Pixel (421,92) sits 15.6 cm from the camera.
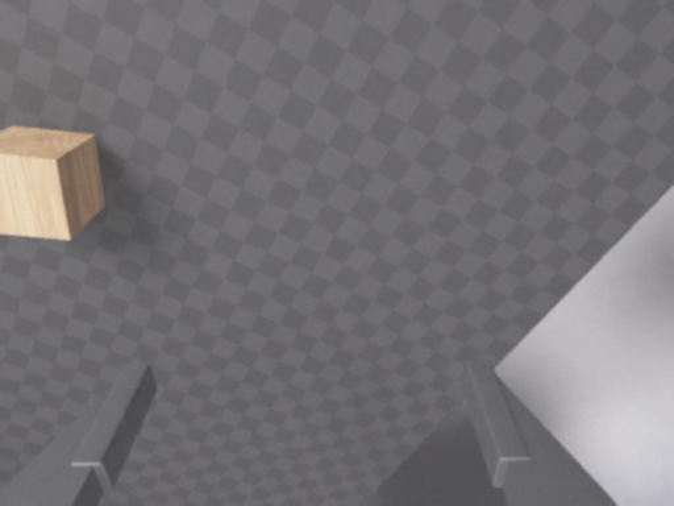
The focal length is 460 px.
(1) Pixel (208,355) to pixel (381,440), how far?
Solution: Roughly 10.2 cm.
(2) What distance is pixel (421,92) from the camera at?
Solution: 15.6 cm.
